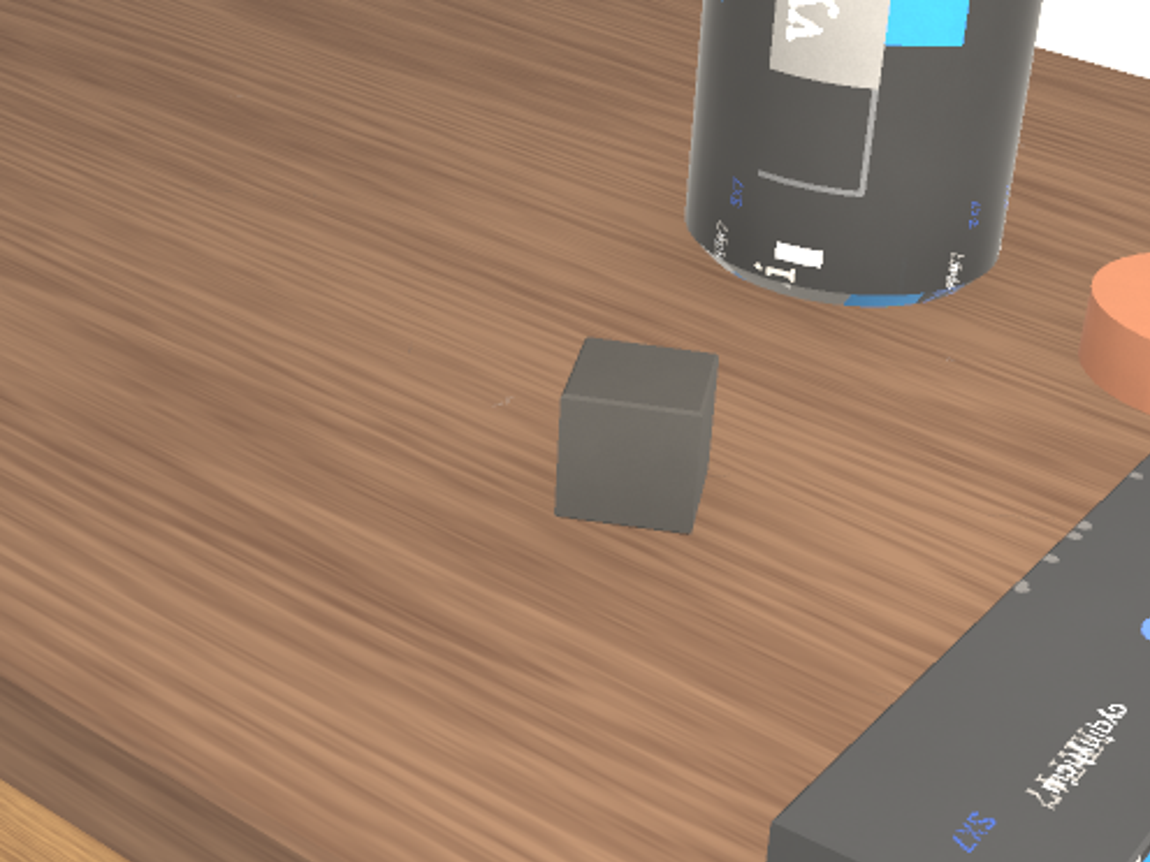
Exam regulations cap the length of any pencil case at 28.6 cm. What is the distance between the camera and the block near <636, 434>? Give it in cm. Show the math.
Real size ≈ 3.1 cm
Edge pixels: (560, 425), (709, 445)
Apparent size = √((709 − 560)² + (445 − 425)²) = 150 px
Focal length ≈ 2010 px
Depth = focal length × real size / apparent size = 2010 × 3.1 / 150 = 41.5 cm
